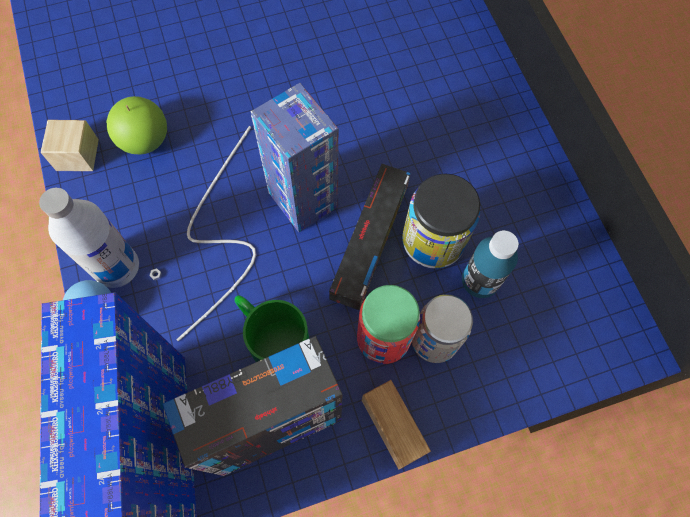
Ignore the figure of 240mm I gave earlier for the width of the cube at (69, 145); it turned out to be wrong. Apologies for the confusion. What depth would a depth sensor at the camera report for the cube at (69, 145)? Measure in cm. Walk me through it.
Physical size ~ 7.1 cm
Endpoints: (42, 145), (97, 145)
Apparent size = 97 - 42 = 55 px
Focal length ~ 620 px
Distance = focal length * physical size / apparent size = 620 * 7.1 / 55 = 80.0 cm
